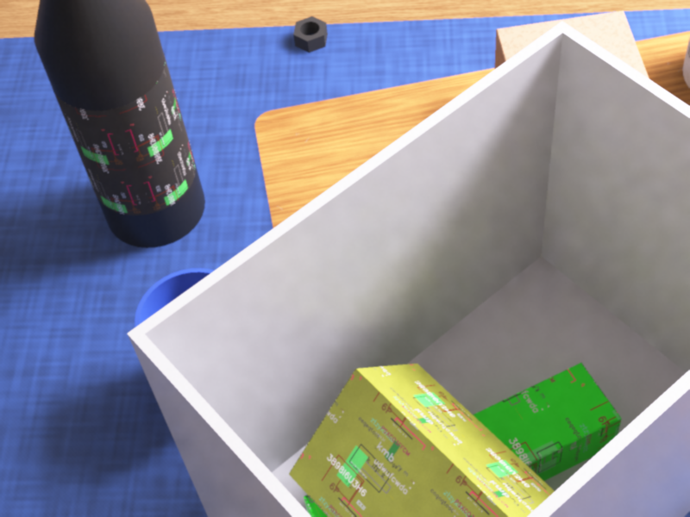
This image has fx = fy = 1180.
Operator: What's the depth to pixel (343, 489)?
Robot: The camera is 0.678m from pixel (343, 489).
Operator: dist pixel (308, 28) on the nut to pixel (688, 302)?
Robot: ~0.419m
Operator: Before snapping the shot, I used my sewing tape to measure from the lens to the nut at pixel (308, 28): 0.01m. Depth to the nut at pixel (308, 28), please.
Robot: I think there's been a mix-up: it looks like 0.984m, not 0.01m.
